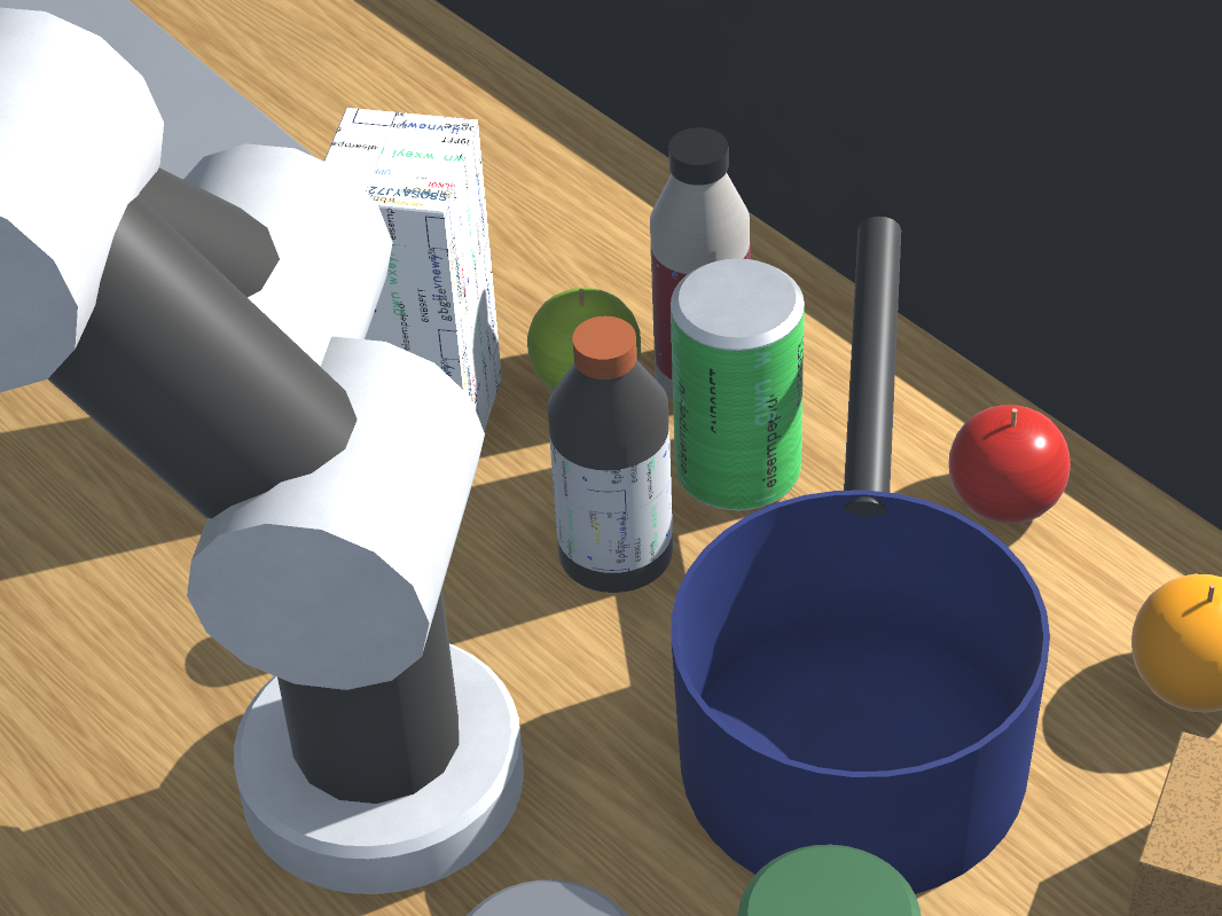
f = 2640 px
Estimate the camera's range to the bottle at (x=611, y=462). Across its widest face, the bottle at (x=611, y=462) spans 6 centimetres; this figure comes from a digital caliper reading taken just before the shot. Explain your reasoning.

Actual size ≈ 6.0 cm (given)
Edge pixels: (552, 456), (670, 452)
Apparent size = √((670 − 552)² + (456 − 452)²) = 118 px
Distance = focal length × actual size ÷ apparent size = 2640 × 6.0 ÷ 118 = 134.2 cm
